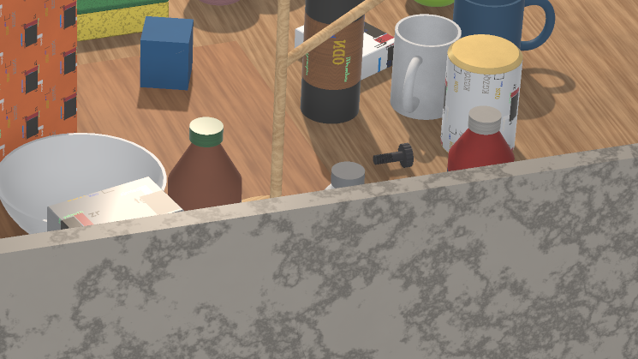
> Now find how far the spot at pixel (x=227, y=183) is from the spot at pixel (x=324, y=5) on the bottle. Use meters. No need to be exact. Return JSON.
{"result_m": 0.3}
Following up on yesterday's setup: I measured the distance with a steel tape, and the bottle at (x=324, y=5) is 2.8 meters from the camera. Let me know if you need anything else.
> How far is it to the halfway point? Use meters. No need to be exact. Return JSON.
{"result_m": 1.4}
